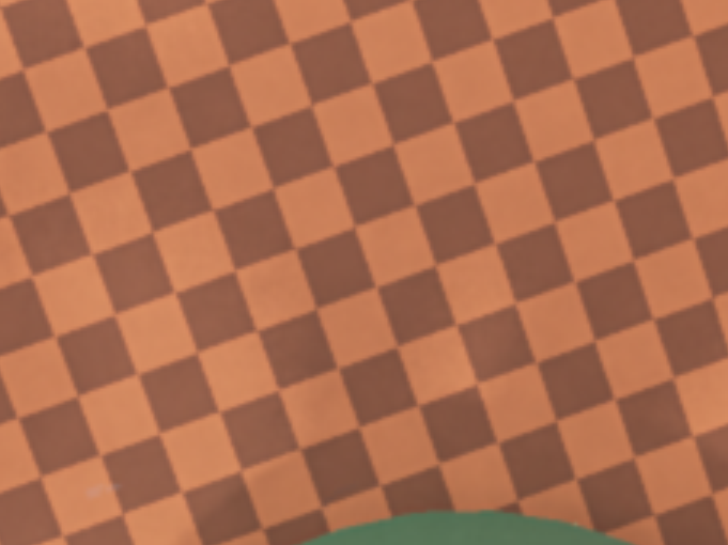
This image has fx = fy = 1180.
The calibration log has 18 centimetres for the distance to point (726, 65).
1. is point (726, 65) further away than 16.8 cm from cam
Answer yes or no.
yes
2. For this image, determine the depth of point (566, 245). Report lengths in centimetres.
That's 17.7 cm.
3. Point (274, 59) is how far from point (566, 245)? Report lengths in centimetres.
5 cm
